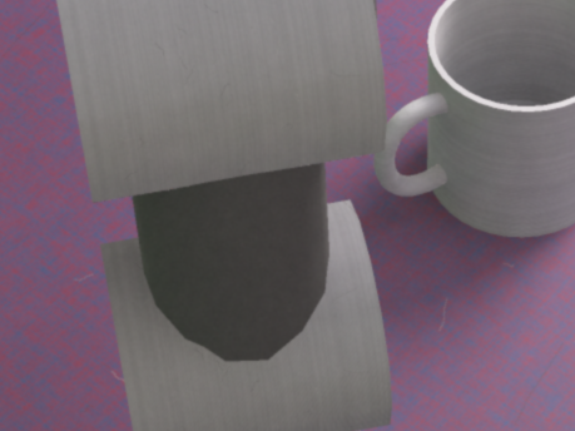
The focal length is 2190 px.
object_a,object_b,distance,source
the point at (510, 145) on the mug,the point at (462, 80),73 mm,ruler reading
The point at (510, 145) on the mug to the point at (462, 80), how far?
73 mm.
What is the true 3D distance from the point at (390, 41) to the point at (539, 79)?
Approximately 77 mm.
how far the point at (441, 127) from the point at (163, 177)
Approximately 326 mm.
